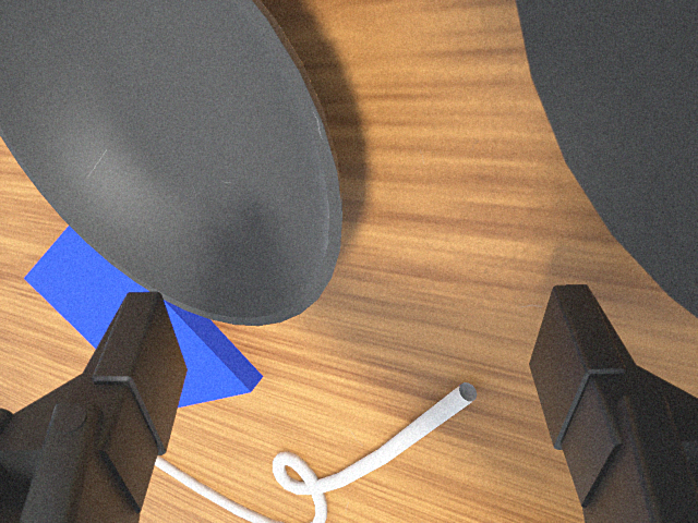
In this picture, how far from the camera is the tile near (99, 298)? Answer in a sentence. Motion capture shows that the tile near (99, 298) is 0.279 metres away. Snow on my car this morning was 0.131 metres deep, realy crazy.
It's 0.279 metres away.
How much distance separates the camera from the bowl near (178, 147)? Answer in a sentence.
It's 0.186 metres away.
